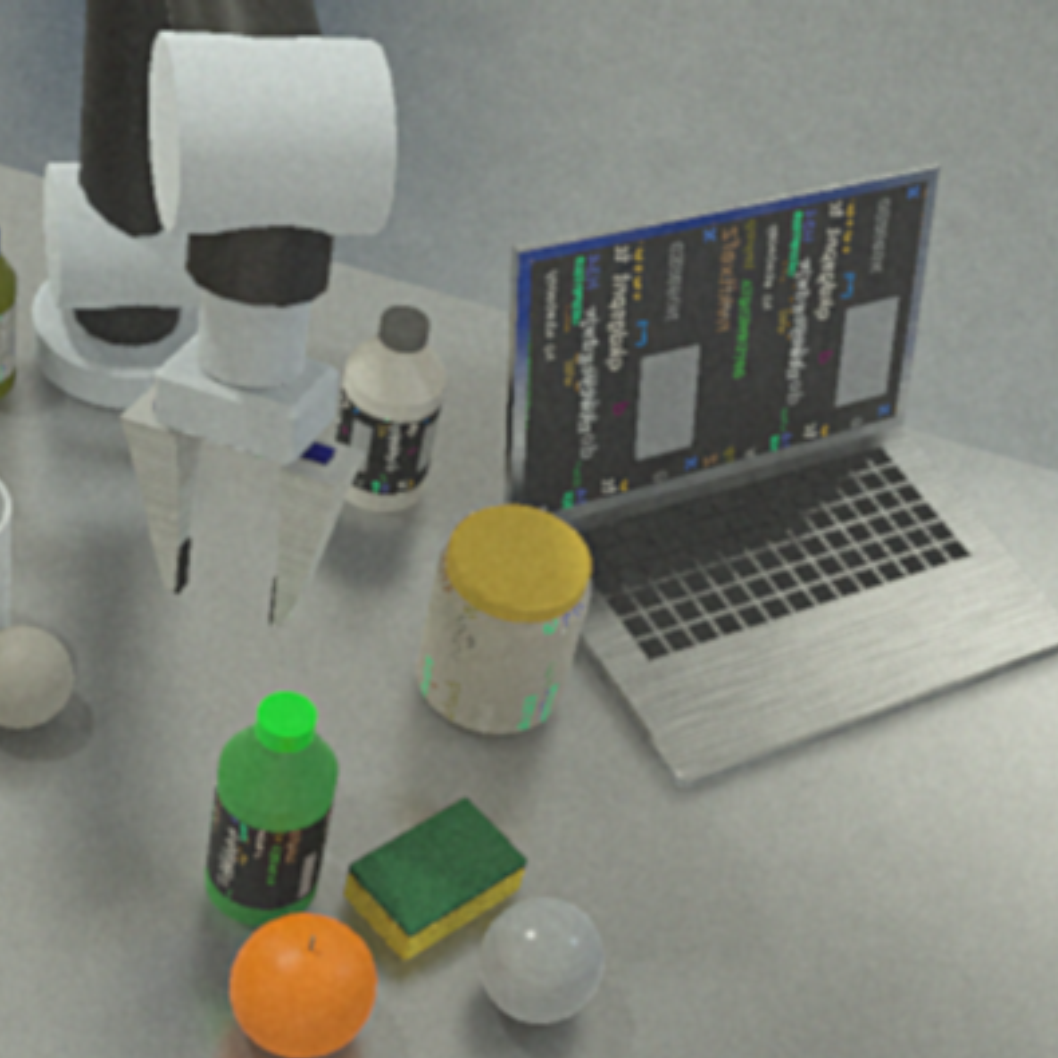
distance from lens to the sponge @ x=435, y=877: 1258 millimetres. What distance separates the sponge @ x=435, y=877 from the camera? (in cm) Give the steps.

Distance from the camera = 125.8 cm (your figure)
So the depth is 125.8 cm.
